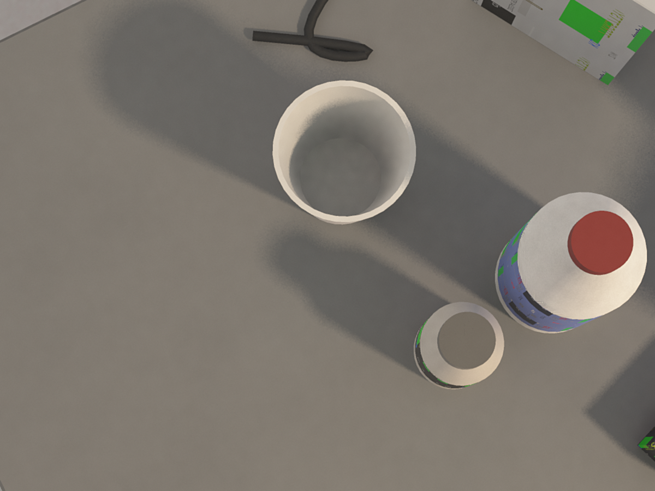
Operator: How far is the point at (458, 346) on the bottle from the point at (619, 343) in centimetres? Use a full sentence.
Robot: Measured in 3D, the distance from the point at (458, 346) on the bottle to the point at (619, 343) is 14 cm.
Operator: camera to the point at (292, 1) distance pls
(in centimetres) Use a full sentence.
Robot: Seen from the camera, the point at (292, 1) lies at a depth of 110.9 cm.
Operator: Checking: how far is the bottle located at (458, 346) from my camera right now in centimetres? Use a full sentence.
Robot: The bottle located at (458, 346) is at a depth of 99 cm.
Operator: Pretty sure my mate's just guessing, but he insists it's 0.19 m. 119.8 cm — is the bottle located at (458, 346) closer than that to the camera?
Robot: Yes
